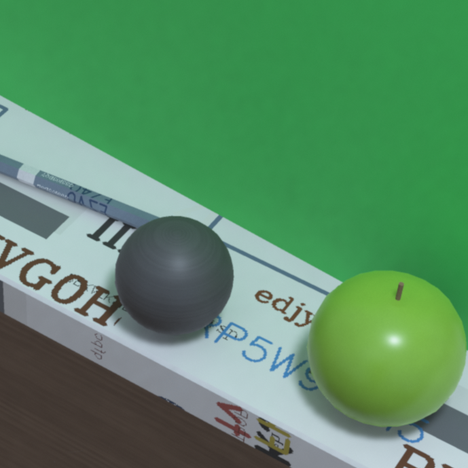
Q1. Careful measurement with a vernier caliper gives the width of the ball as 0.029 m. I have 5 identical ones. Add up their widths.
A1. 0.145 m.

